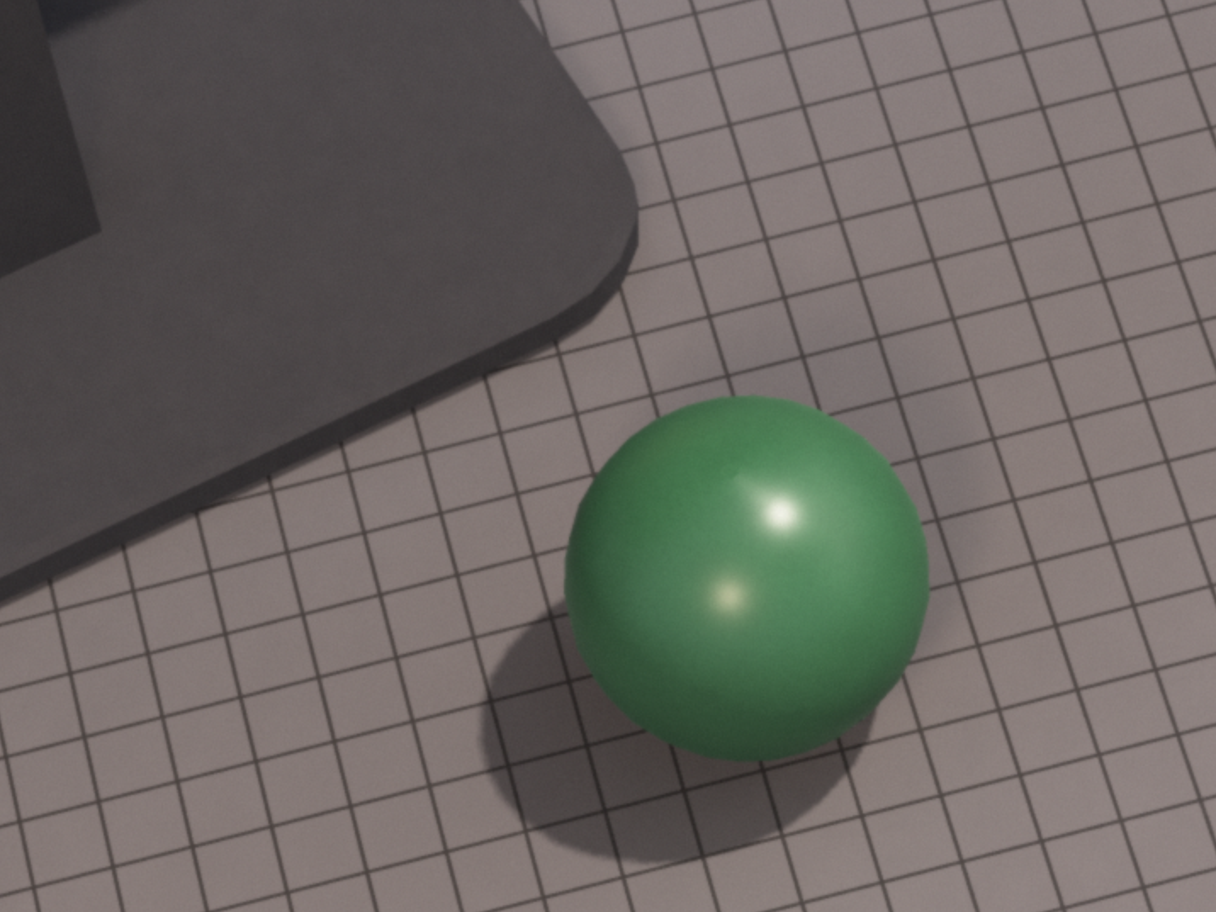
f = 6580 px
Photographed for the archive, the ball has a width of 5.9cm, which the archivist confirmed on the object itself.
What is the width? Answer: 5.9cm
